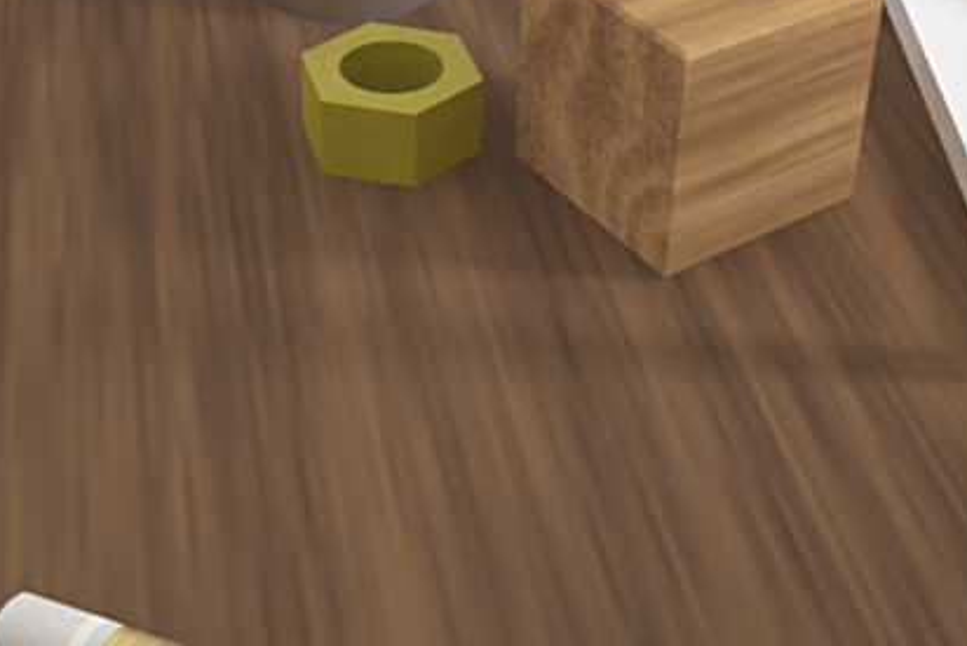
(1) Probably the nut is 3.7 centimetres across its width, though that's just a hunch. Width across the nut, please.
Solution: 3.4 centimetres
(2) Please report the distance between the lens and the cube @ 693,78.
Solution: 30.8 centimetres
